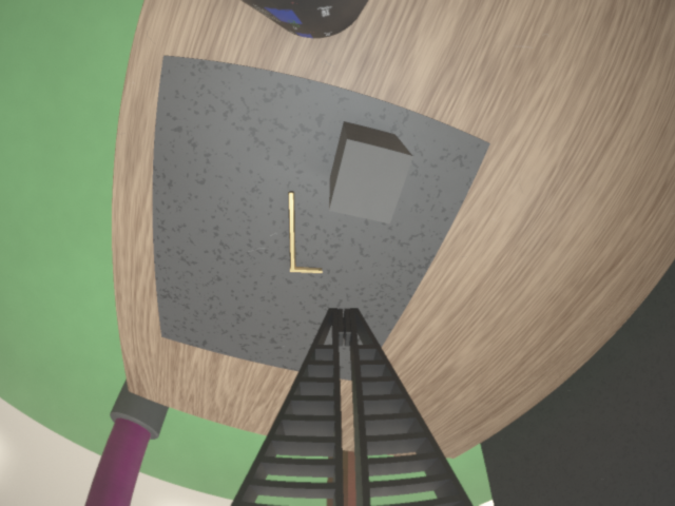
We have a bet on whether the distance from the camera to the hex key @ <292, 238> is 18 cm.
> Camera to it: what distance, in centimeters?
21 cm
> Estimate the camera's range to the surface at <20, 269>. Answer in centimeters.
102 cm
